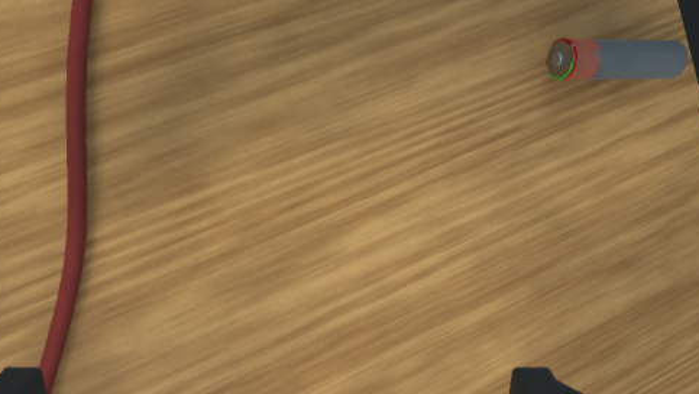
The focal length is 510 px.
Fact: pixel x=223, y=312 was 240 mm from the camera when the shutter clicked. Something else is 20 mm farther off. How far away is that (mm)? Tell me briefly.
Going by the figure you gave, it's 260 mm.
